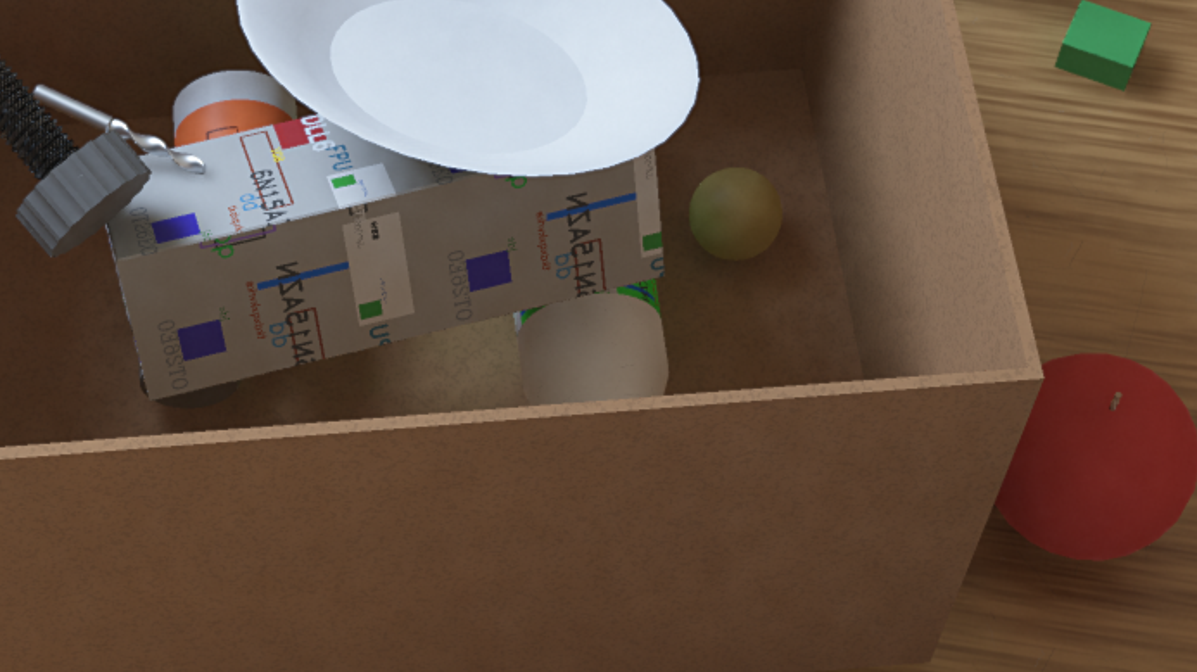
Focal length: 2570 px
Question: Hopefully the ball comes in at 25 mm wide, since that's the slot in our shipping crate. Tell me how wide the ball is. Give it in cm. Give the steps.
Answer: Distance from the camera ≈ 109.1 cm
Endpoints: (690, 214), (781, 214)
Apparent size = 781 - 690 = 91 px
Real size = distance from the camera * apparent size / focal length = 109.1 * 91 / 2570 = 3.9 cm
